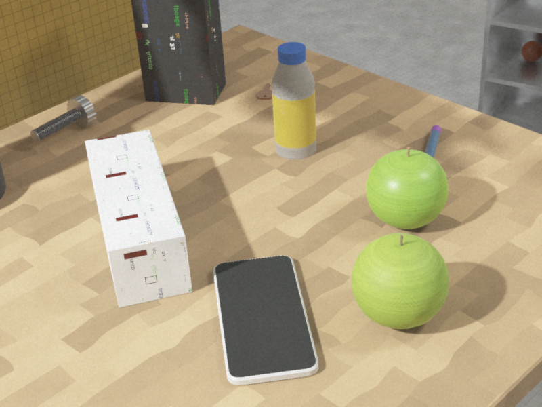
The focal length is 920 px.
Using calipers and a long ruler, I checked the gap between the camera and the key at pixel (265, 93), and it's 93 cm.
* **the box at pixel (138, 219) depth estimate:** 66.9 cm
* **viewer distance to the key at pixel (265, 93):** 93 cm
